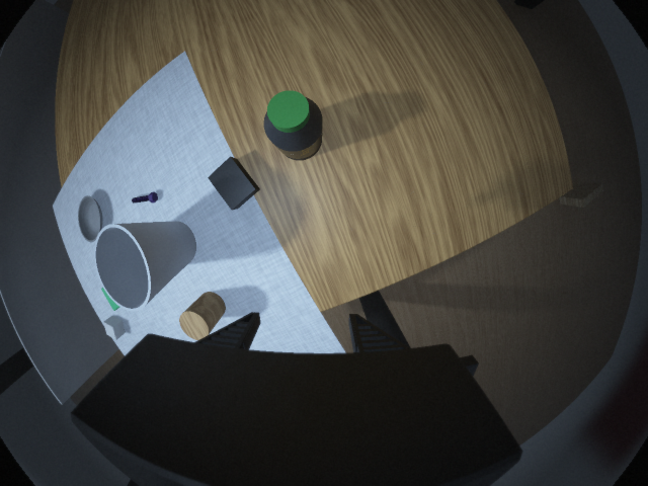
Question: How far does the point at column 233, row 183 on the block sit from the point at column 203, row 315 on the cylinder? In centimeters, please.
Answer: 15.1cm

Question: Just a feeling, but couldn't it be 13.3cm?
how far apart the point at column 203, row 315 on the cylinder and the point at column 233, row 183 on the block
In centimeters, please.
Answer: 15.1cm

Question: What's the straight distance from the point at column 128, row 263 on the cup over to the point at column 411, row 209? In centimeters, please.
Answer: 34.1cm

